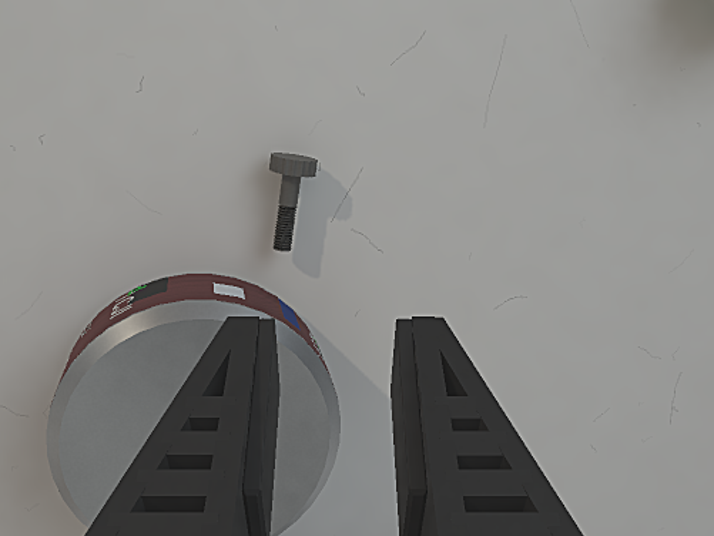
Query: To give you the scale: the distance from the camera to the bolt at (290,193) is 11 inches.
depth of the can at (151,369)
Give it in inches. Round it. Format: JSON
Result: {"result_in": 10}
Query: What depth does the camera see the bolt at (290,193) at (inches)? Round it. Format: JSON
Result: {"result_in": 11}
